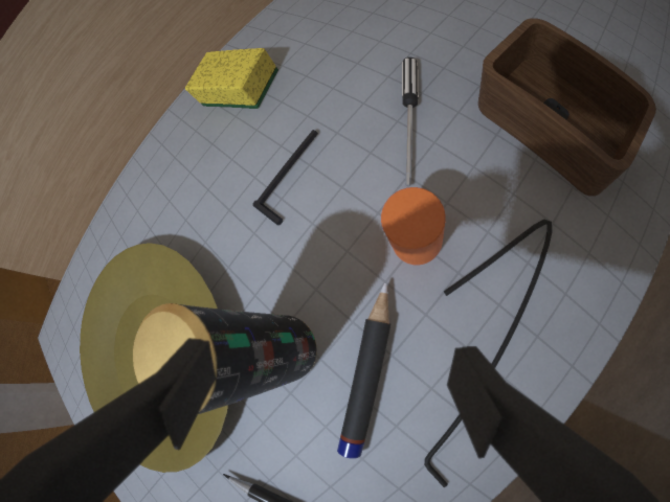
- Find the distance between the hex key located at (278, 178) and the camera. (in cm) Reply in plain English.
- Close to 28.2 cm.
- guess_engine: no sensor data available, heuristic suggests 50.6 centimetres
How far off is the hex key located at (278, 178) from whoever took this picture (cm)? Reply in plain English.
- The camera is 28.2 cm from the hex key located at (278, 178).
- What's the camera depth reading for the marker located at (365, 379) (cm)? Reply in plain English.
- It's roughly 21.3 cm from the lens.
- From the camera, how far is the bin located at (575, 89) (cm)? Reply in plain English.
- Somewhere near 22.3 cm.
